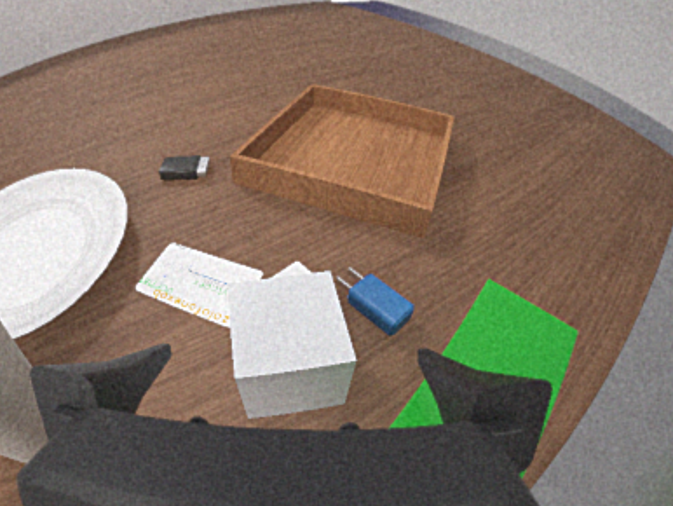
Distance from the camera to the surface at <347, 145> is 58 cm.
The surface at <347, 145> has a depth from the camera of 58 cm.
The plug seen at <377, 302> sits 36 cm from the camera.
